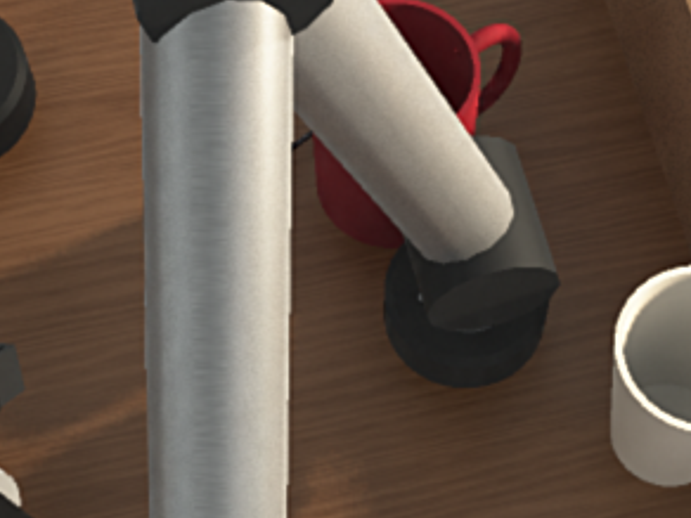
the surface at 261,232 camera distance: 531 mm.
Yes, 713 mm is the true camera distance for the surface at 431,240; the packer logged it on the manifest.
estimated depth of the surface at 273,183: 530 mm.
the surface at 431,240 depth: 713 mm.
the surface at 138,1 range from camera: 492 mm.
